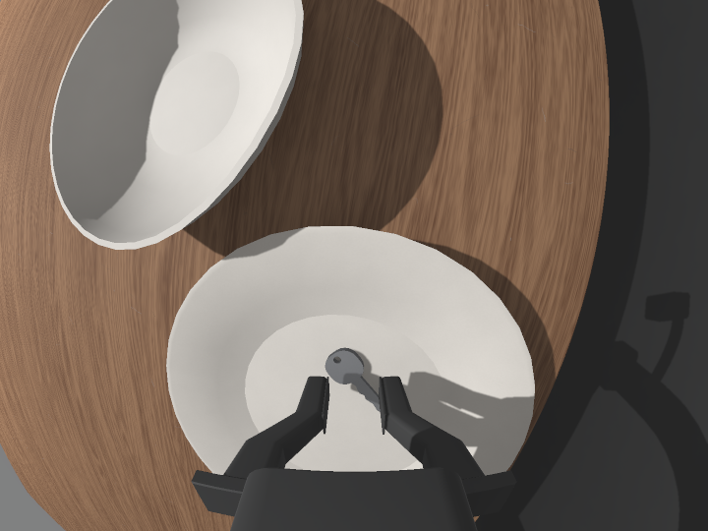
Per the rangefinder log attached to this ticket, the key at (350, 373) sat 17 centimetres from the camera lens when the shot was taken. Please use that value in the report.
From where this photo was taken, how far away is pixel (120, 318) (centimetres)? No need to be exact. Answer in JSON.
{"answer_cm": 20}
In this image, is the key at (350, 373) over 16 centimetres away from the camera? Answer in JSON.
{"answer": true}
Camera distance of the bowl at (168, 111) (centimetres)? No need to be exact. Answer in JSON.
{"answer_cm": 16}
